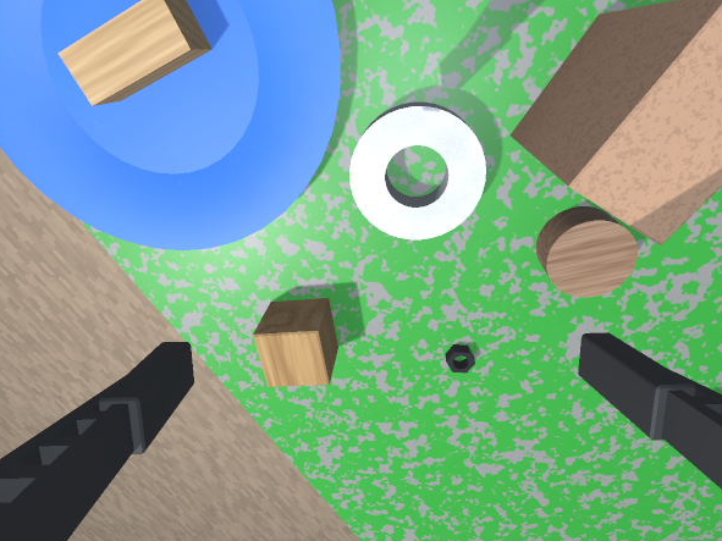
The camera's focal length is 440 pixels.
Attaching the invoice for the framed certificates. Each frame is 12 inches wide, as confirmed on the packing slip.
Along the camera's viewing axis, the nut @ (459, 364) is 11 inches out.
